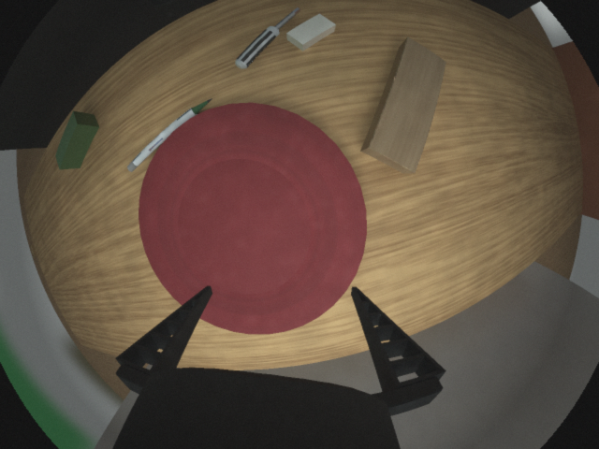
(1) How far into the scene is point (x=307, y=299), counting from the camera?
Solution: 21.9 centimetres
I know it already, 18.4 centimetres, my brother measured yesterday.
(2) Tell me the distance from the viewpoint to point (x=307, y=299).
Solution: 18.4 centimetres
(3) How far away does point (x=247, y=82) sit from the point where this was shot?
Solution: 14.8 centimetres
